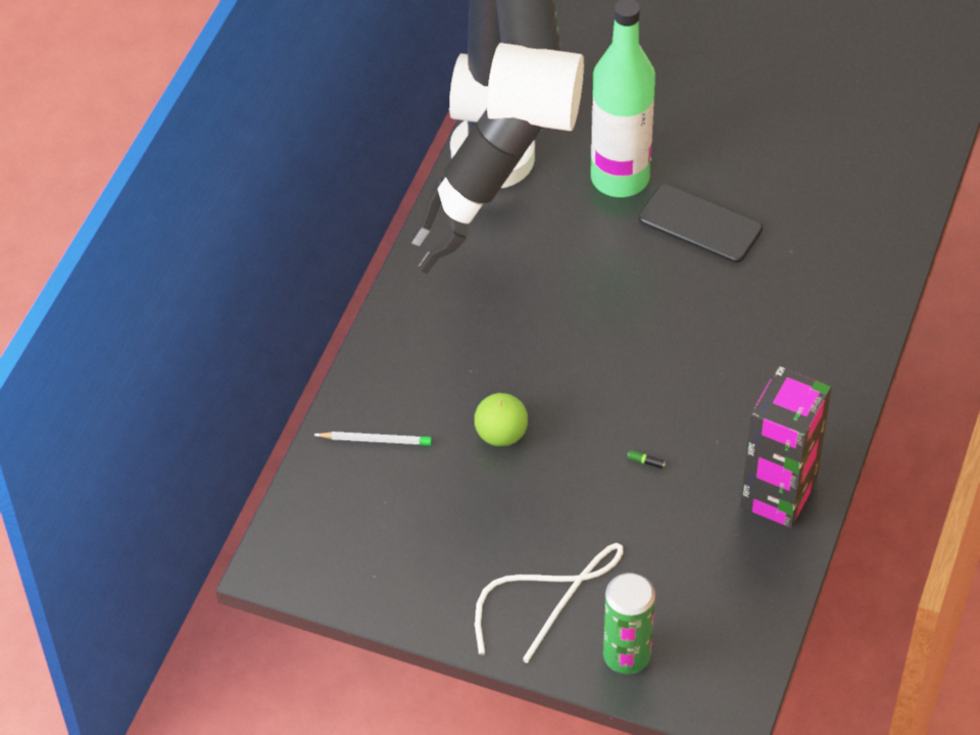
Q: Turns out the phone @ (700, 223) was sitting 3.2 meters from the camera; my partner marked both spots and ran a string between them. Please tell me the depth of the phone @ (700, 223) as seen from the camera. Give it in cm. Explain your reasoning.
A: Distance ≈ 320.0 cm, as given
No estimate is needed, so the answer is 320.0 cm.
